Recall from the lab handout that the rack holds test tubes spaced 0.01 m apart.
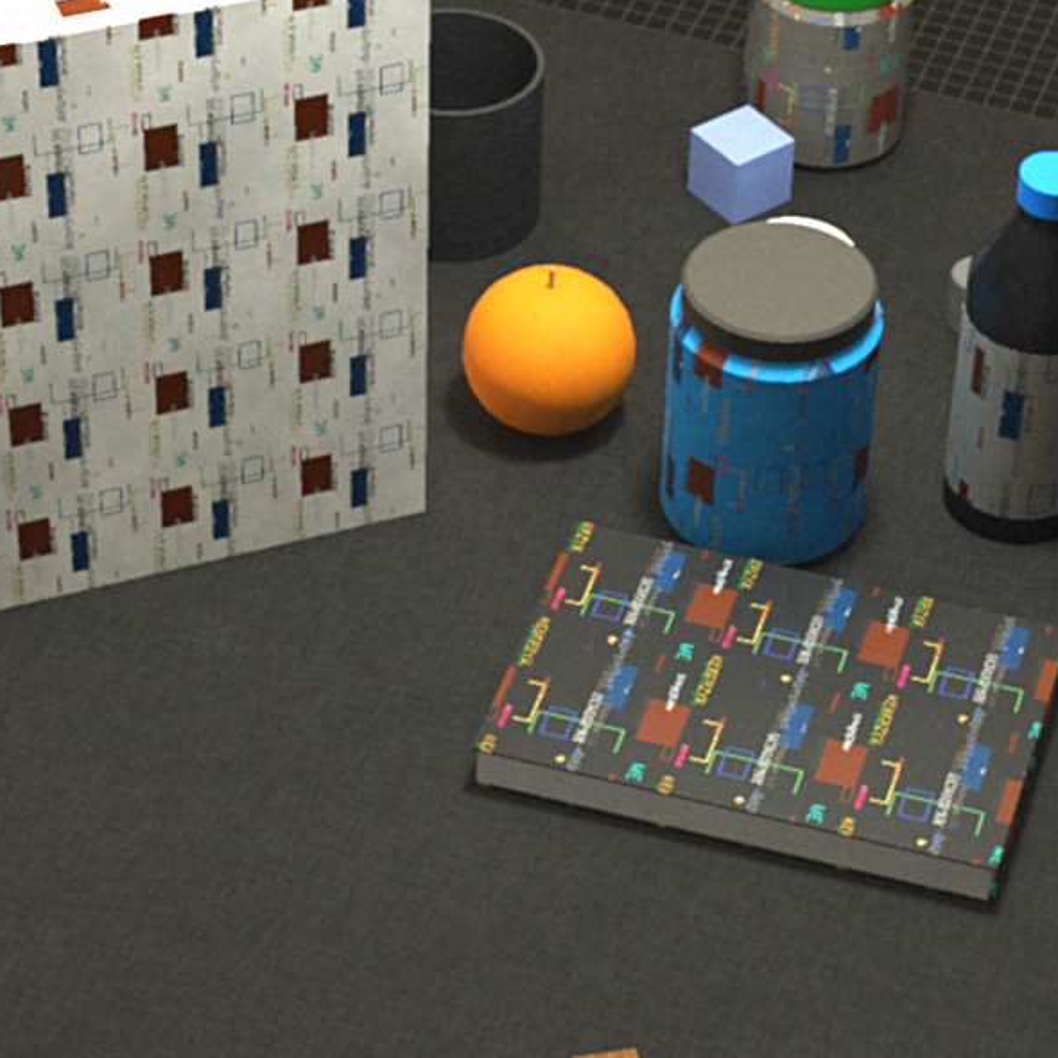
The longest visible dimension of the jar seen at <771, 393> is 0.15 m.
